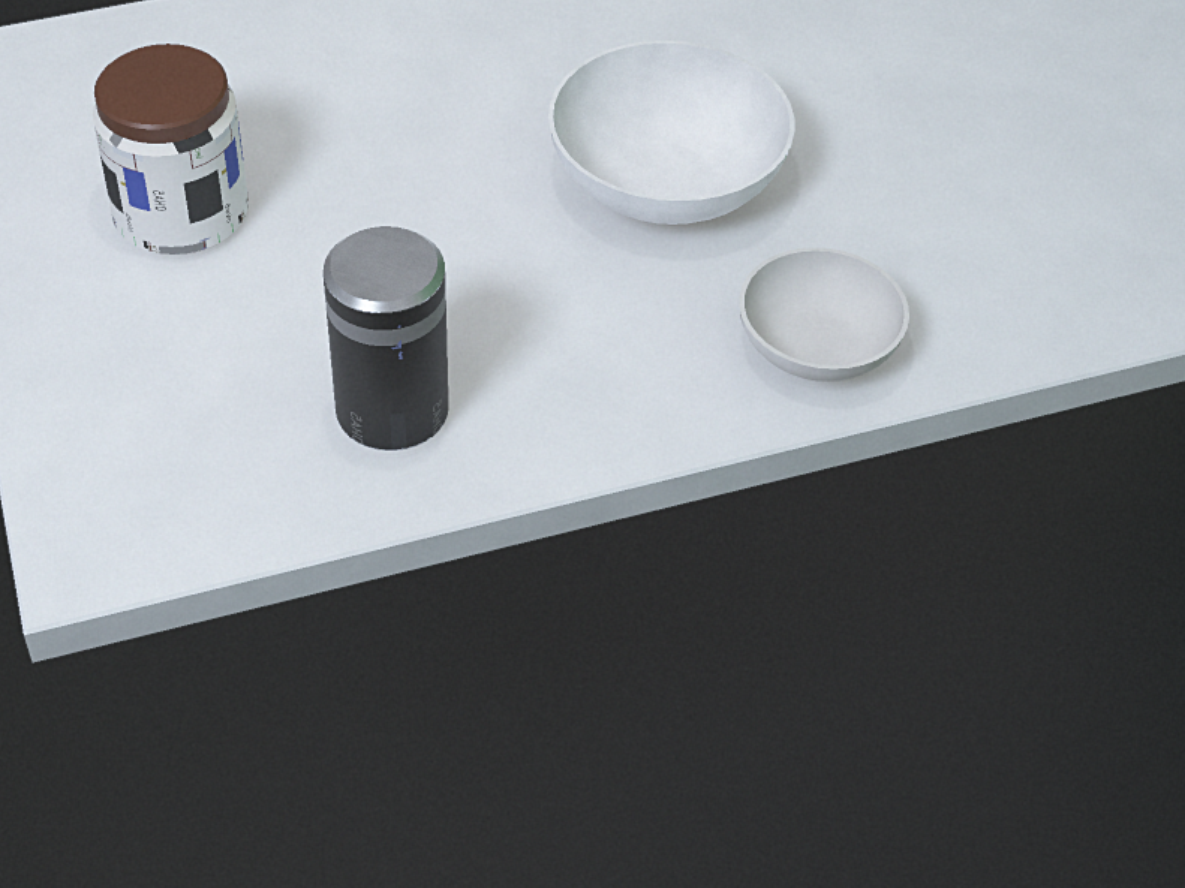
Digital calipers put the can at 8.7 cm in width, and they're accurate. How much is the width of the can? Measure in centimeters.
8.7 cm

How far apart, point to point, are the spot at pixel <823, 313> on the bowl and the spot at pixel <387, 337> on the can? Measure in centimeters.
40.8 cm

